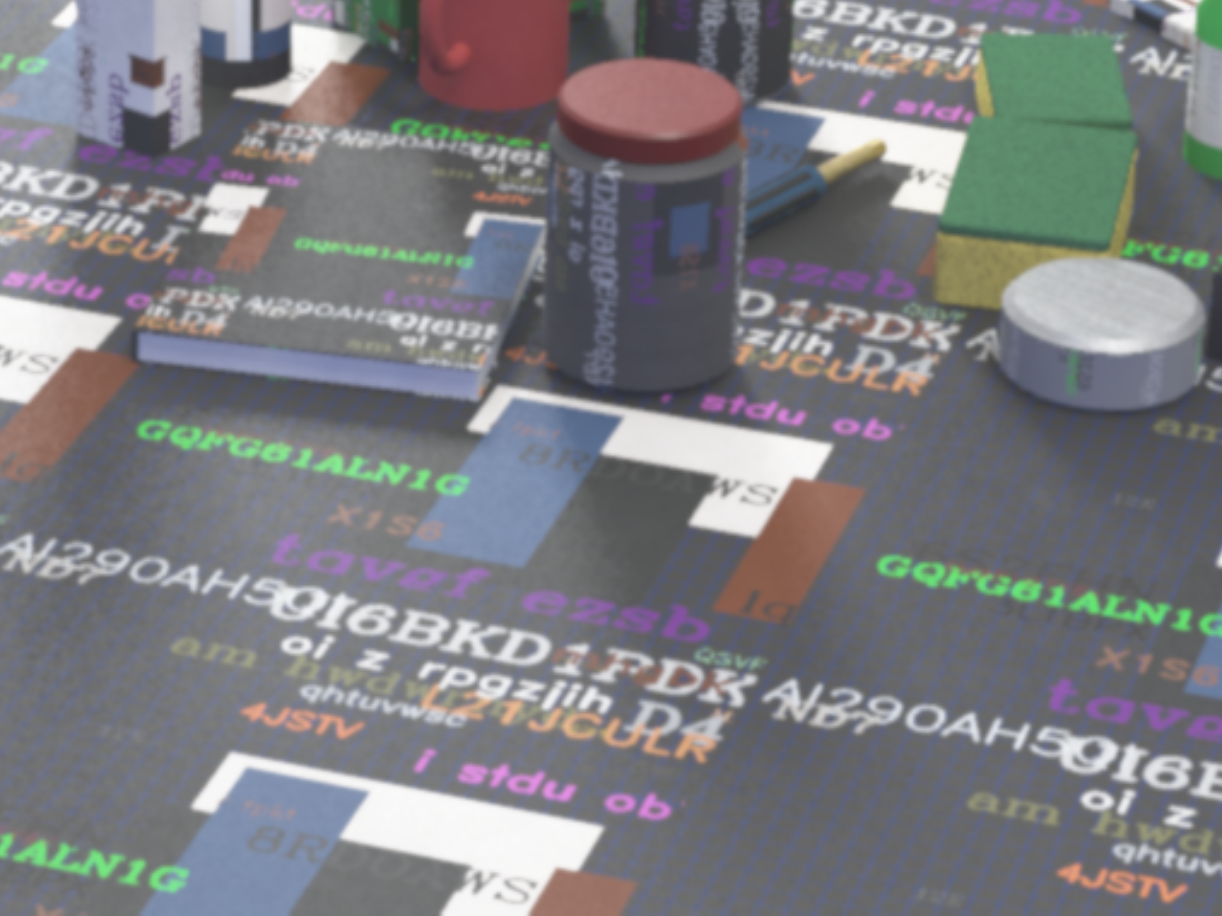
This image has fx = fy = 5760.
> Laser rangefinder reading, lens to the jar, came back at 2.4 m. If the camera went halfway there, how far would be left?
1.2 m
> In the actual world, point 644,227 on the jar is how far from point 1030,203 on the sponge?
About 0.21 m
